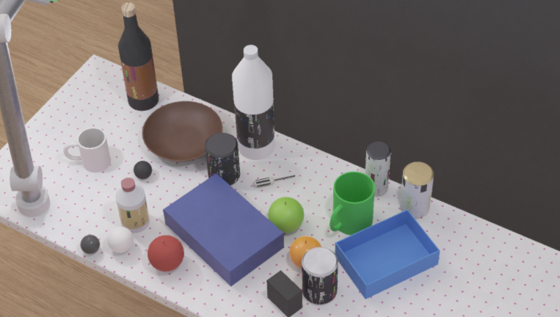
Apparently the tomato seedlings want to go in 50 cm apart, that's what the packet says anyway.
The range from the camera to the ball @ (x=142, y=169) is 260 cm.
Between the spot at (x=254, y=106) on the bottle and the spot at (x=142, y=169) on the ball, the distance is 30 cm.
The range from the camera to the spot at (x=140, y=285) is 244 cm.
